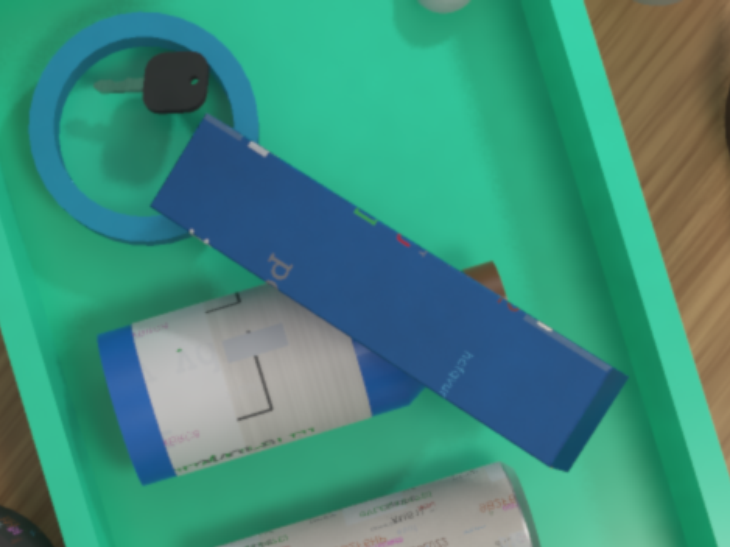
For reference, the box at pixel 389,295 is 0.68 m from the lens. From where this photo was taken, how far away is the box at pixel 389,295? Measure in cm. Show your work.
Depth = 68.0 cm, as given
Answer: 68.0 cm
